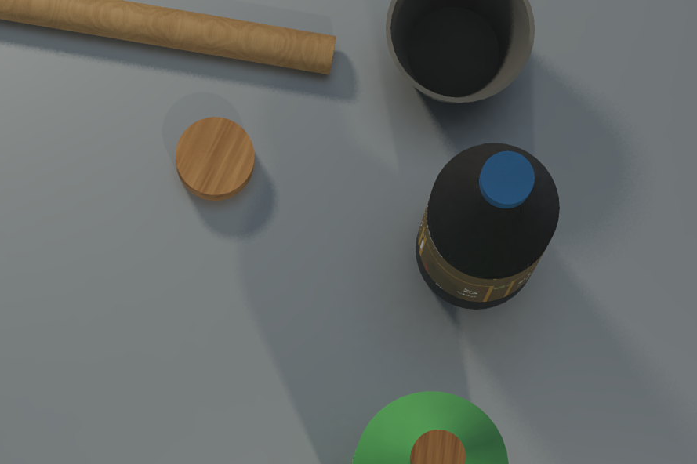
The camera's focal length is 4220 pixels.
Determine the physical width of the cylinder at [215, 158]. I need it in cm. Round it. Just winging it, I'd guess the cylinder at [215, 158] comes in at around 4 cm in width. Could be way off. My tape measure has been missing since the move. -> The cylinder at [215, 158] measures 5 cm across.
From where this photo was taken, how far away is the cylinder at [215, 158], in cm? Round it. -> The cylinder at [215, 158] has a depth from the camera of 263 cm.
